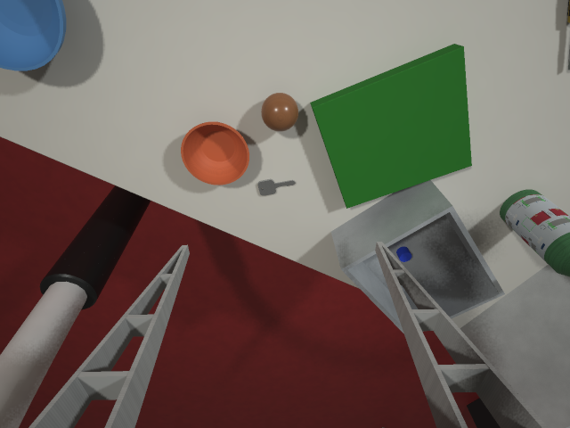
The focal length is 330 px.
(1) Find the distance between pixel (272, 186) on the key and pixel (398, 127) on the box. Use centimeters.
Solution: roughly 18.8cm
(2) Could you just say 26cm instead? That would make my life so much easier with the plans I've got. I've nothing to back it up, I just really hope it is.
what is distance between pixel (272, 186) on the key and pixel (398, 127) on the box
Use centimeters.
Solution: roughly 18.8cm
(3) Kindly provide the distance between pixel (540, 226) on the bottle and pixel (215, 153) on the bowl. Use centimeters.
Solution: roughly 45.8cm
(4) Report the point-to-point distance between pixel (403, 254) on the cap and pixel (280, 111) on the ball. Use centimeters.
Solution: roughly 32.2cm
